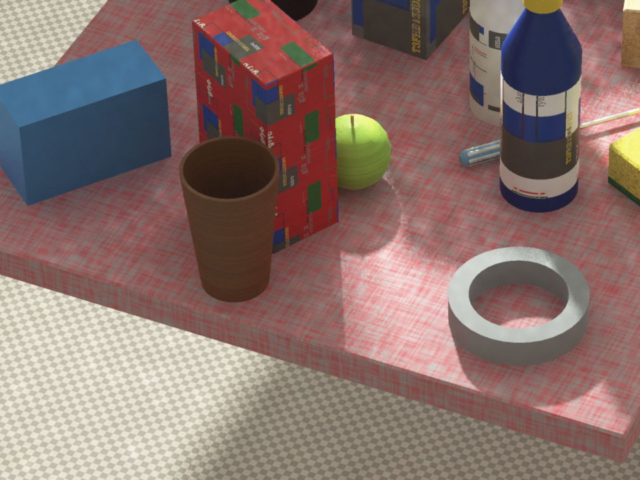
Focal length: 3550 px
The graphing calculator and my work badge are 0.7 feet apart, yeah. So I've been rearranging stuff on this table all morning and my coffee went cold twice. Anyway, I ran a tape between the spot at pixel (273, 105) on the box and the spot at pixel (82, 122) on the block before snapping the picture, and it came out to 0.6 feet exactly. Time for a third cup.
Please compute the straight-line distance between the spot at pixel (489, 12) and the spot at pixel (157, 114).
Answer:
0.9 feet
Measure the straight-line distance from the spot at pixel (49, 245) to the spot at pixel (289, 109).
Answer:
0.7 feet
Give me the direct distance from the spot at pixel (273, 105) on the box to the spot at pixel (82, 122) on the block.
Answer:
0.6 feet
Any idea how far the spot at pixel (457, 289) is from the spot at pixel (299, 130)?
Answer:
0.5 feet
